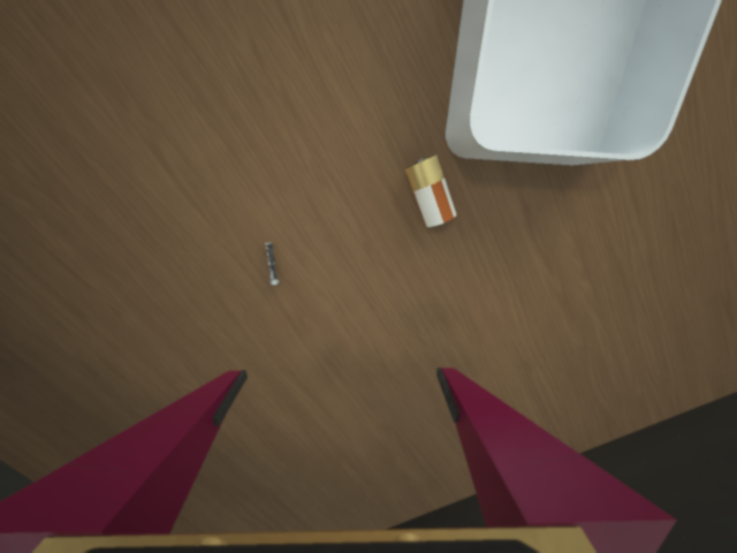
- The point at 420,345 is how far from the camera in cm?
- 27.9 cm
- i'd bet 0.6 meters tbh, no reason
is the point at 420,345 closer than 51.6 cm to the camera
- Yes
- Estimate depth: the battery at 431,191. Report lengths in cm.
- 20.4 cm
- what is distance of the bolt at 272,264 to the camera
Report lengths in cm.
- 24 cm
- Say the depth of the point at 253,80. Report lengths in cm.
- 20 cm
